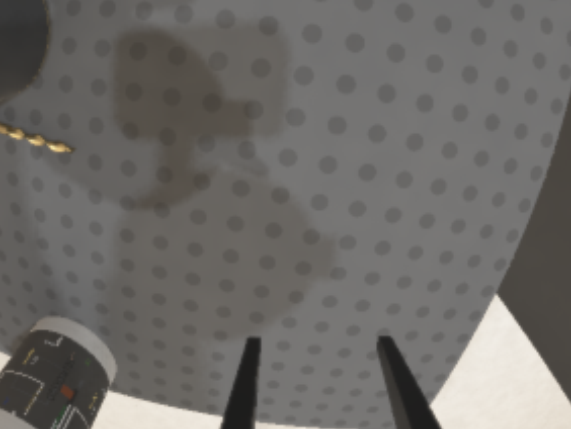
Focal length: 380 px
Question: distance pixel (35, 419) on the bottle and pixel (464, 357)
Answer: approximately 1415 mm

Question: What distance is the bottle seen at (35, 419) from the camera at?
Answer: approximately 153 mm

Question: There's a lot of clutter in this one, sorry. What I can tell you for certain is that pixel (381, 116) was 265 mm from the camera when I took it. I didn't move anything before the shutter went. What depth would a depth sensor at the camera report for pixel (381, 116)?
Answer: 265 mm

